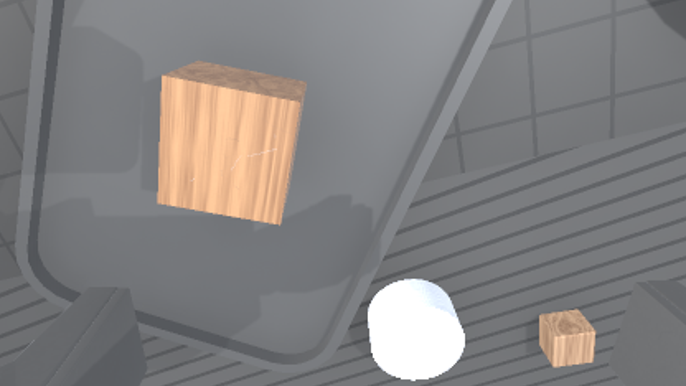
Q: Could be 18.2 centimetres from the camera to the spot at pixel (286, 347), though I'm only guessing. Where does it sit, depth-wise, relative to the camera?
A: 24.3 centimetres
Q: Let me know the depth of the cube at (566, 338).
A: 22.7 centimetres
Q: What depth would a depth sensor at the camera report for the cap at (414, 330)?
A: 21.7 centimetres
